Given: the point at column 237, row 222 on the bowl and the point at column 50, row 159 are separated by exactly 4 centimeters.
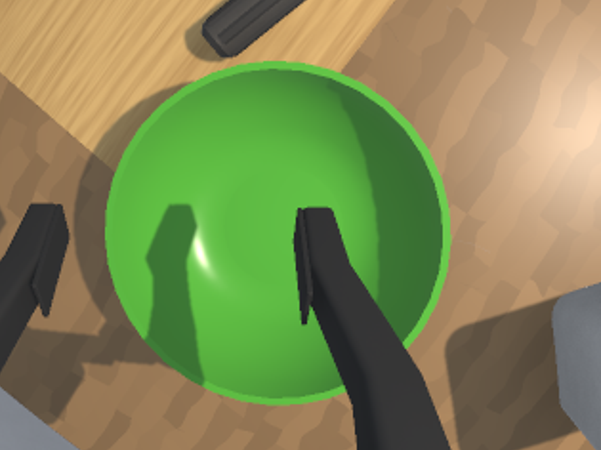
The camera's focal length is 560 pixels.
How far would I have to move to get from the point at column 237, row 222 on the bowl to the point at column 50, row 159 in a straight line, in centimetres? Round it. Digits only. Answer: 4
